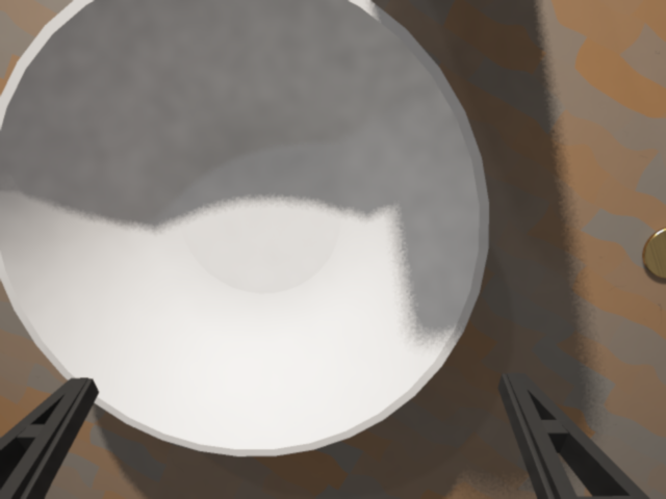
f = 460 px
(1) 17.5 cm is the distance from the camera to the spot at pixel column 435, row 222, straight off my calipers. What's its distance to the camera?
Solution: That's given as 17.5 cm.
